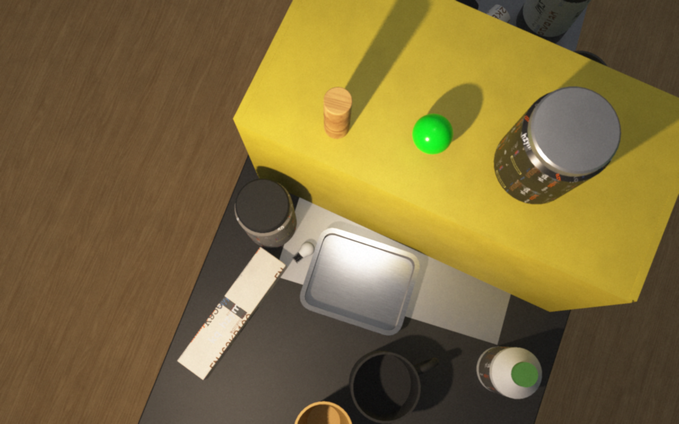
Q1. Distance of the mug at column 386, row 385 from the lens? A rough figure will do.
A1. about 102 centimetres

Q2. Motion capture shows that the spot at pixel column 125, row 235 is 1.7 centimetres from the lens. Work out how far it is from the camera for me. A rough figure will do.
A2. 1.7 centimetres can't be right. It looks like about 185 centimetres.

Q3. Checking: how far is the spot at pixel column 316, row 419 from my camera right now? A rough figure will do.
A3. about 101 centimetres

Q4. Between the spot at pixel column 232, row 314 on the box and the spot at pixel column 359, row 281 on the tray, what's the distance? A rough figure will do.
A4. about 18 centimetres

